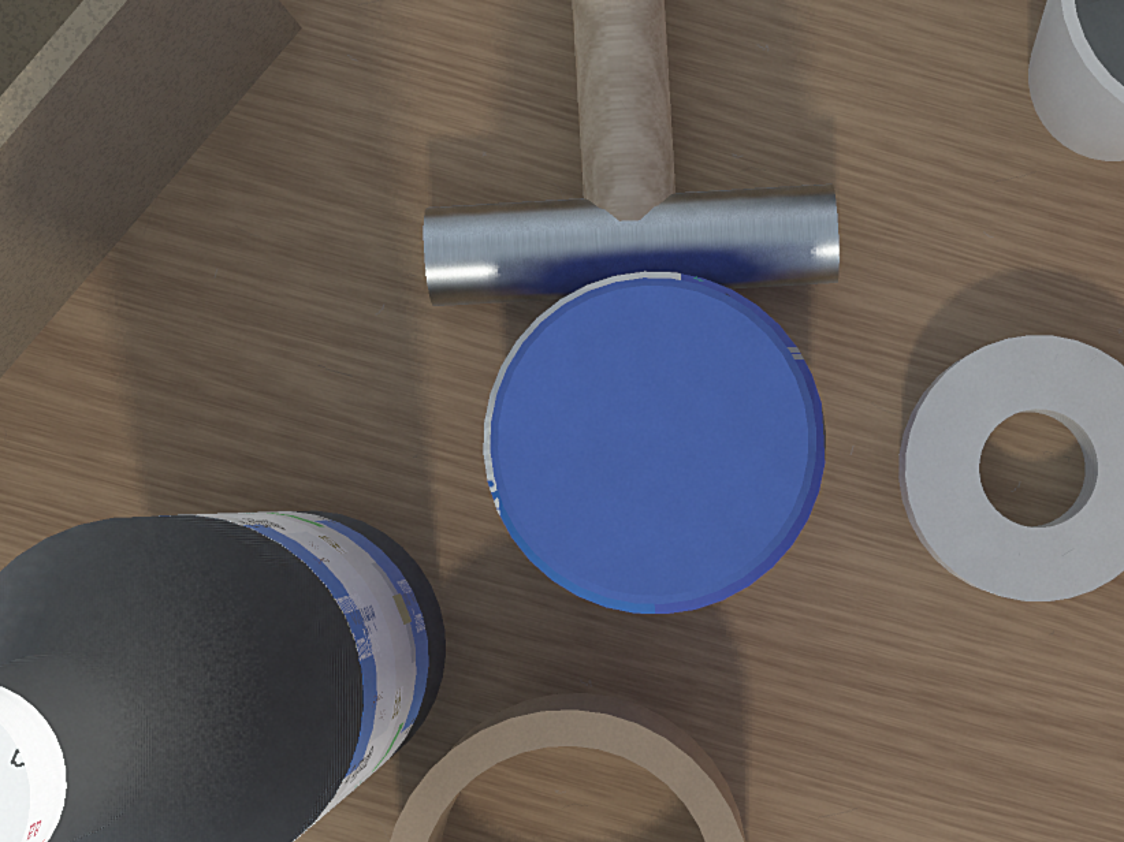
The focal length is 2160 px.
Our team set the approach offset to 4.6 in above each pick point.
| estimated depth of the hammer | 22.6 in. |
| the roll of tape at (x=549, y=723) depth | 21.7 in. |
